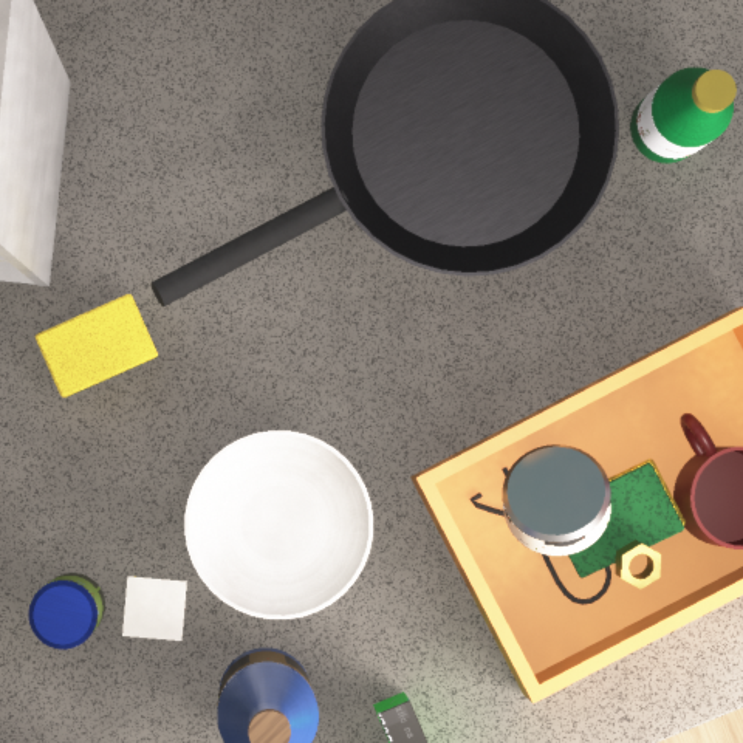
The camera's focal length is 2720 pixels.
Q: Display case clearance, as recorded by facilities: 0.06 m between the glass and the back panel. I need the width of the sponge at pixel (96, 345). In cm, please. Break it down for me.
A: Distance from the camera ≈ 219.5 cm
Edges: (82, 315), (110, 377)
Apparent span = √((110 - 82)² + (377 - 315)²) = 68 px
Physical span = distance from the camera × apparent span / focal length = 219.5 × 68 / 2720 = 5.5 cm
